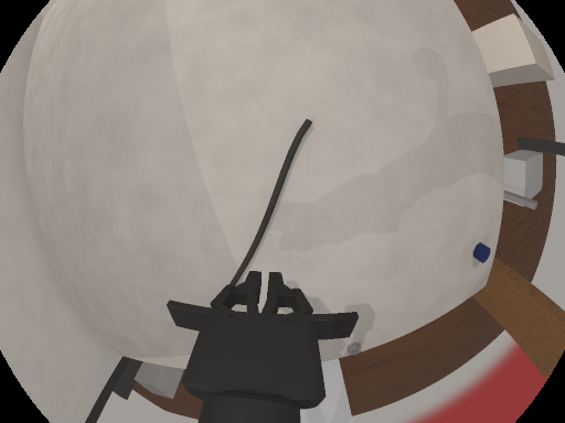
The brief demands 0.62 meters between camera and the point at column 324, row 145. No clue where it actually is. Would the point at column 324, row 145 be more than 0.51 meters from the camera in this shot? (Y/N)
N.
